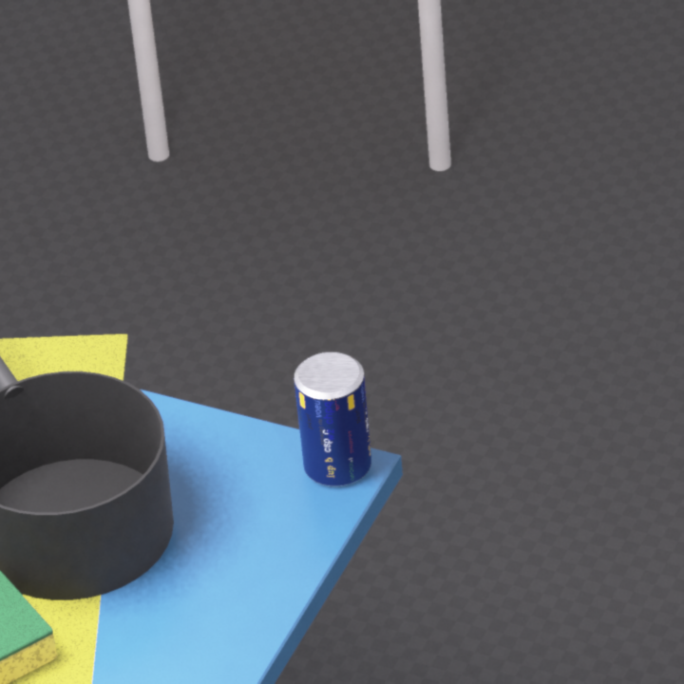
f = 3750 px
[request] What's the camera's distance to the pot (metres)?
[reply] Approx. 3.67 m
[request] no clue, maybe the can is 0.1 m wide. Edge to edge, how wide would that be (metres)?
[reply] Approx. 0.06 m
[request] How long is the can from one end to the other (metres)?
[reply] Approx. 0.13 m
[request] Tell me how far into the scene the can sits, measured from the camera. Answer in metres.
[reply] Approx. 3.55 m
